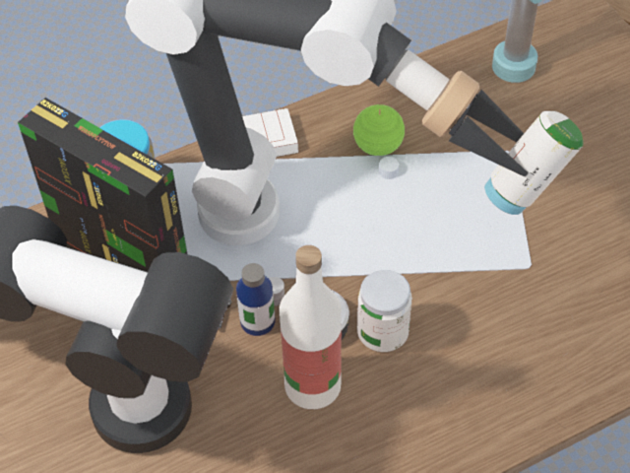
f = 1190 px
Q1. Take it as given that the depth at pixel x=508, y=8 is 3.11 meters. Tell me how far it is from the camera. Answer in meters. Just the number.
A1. 3.11

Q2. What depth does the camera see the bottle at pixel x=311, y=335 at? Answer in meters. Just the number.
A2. 1.44

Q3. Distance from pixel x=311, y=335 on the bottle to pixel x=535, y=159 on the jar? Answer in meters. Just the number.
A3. 0.35

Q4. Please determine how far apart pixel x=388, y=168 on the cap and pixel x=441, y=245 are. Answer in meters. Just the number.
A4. 0.15

